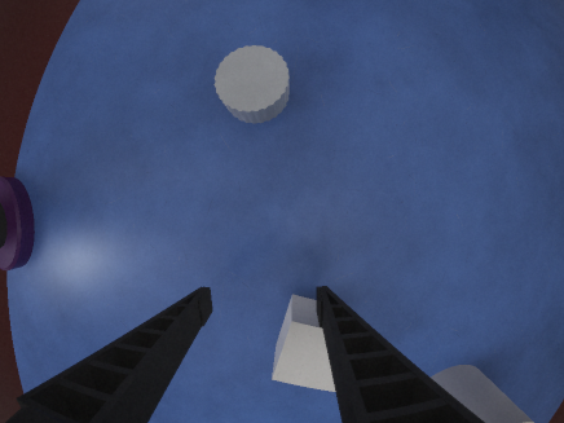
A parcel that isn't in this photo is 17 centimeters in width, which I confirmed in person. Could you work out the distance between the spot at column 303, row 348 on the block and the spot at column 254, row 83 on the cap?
14.7 centimeters
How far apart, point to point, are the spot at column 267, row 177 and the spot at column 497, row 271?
18.9 centimeters
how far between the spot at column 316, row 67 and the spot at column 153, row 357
18.2 centimeters
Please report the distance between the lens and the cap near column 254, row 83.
14.5 centimeters
